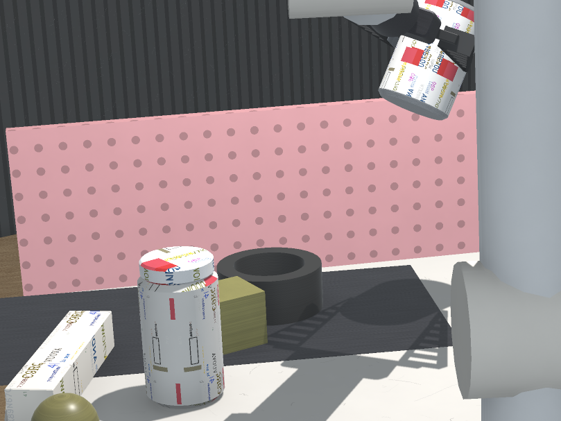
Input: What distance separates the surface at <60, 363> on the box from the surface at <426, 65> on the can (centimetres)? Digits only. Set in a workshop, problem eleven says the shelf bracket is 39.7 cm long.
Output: 44.5
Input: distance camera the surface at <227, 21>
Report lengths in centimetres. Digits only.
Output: 489.1
